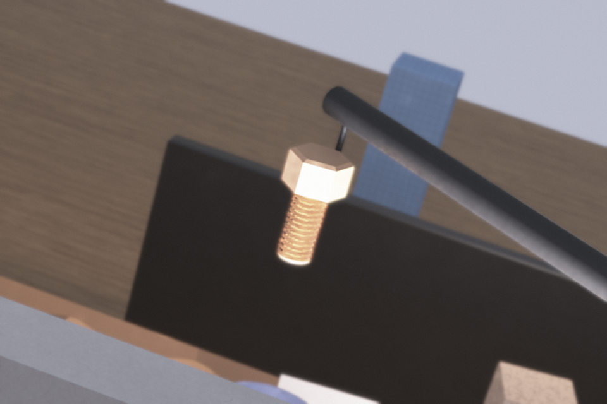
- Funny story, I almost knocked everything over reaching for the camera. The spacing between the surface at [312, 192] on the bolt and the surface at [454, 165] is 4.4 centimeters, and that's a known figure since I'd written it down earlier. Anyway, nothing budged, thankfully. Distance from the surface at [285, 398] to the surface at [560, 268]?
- 53.2 centimeters
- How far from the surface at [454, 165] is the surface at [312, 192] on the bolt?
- 4.4 centimeters
